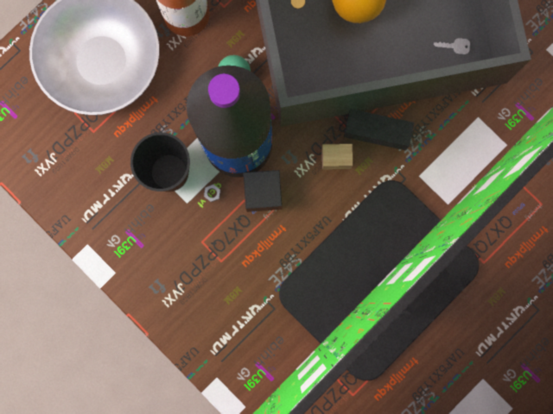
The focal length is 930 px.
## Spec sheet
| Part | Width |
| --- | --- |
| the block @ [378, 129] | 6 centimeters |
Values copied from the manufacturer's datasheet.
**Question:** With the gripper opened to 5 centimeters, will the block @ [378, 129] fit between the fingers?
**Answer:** no

